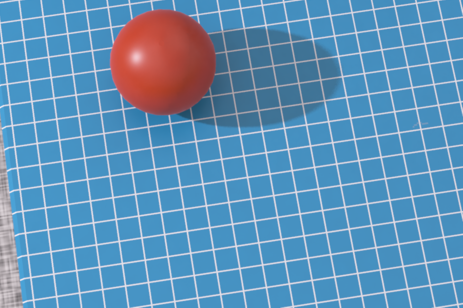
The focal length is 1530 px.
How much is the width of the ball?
roughly 42 millimeters
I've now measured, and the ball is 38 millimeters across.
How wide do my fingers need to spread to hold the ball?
38 millimeters
